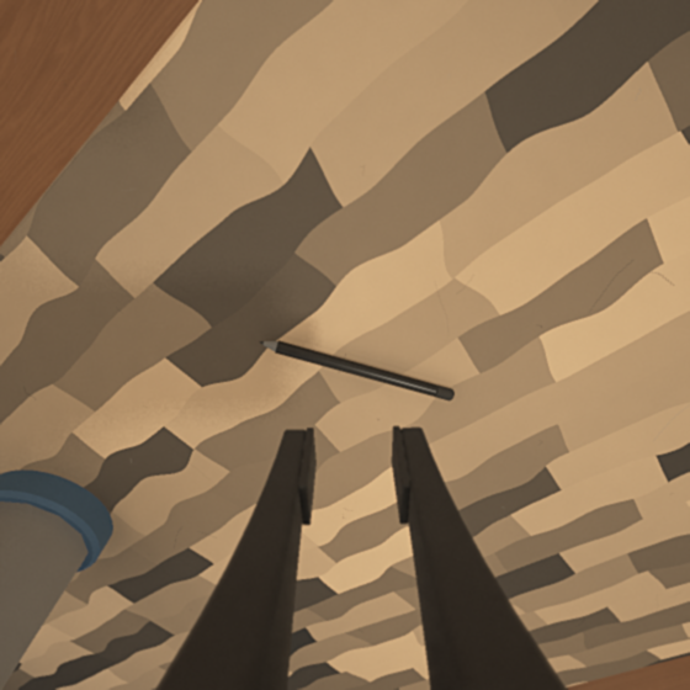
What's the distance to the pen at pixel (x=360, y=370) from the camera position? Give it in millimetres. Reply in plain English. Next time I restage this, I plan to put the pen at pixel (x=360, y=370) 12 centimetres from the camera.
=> It's about 206 mm away.
